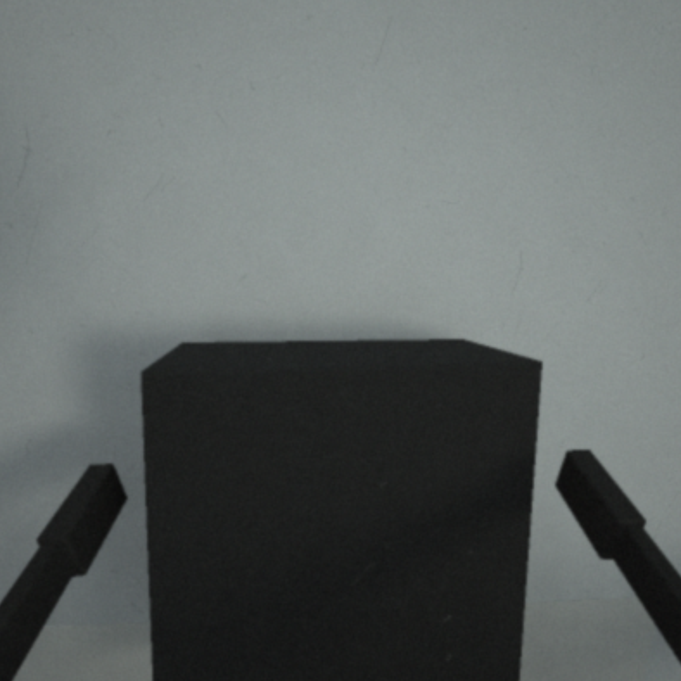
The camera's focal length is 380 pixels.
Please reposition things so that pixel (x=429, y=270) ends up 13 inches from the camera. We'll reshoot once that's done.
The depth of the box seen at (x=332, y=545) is 4 inches.
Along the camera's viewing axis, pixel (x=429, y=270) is 5 inches out.
